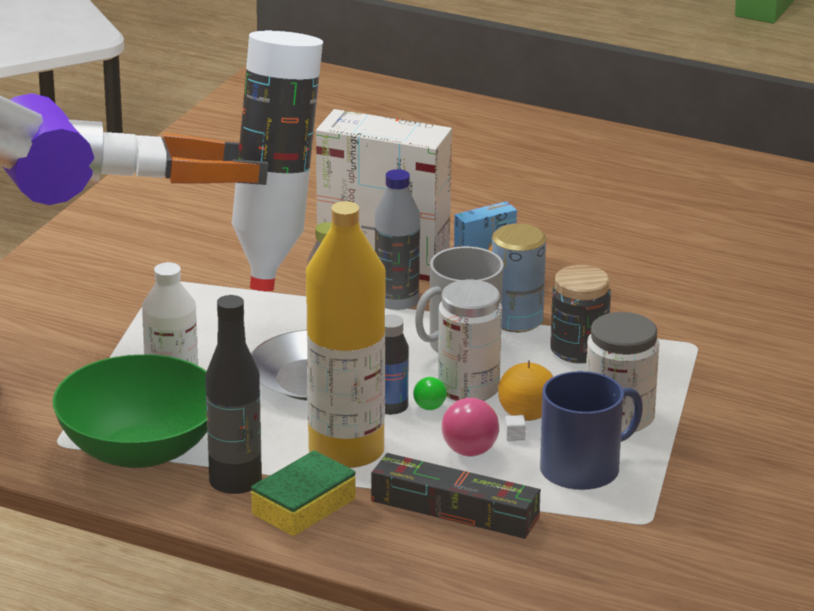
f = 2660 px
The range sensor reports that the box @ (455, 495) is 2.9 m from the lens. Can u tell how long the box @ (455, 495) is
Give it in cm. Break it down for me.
Depth ≈ 290.0 cm, as given
Edge pixels: (370, 474), (539, 515)
Span in the image = sqrt((539 - 370)^2 + (515 - 474)^2) = 174 px
Physical span = depth * span in the image / focal length = 290.0 * 174 / 2660 = 19.0 cm
